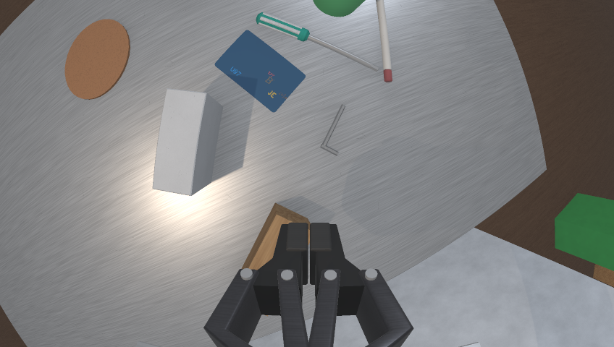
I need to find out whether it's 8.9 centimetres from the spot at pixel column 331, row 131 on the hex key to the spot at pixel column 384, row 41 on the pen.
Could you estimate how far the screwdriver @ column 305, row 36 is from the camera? That's 26.2 centimetres.
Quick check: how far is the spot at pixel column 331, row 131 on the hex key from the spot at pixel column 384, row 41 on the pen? About 12.4 centimetres, straight-line.
